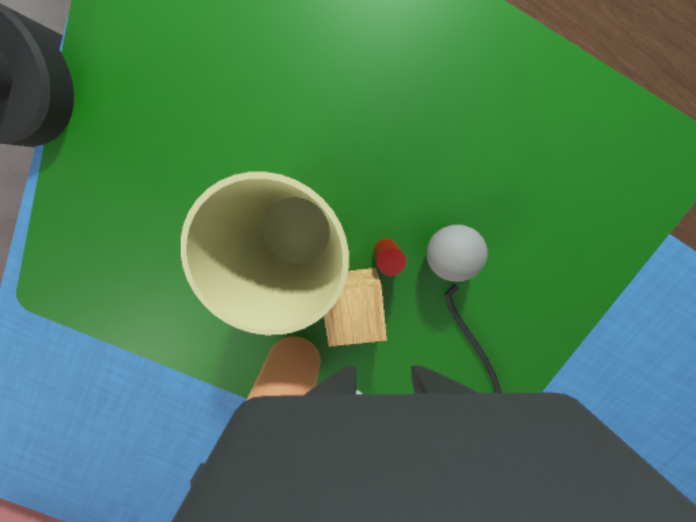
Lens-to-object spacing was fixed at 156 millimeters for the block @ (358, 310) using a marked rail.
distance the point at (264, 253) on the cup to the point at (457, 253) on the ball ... 110 millimeters
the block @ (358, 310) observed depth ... 156 millimeters
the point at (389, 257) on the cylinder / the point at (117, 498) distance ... 310 millimeters
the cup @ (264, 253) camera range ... 170 millimeters
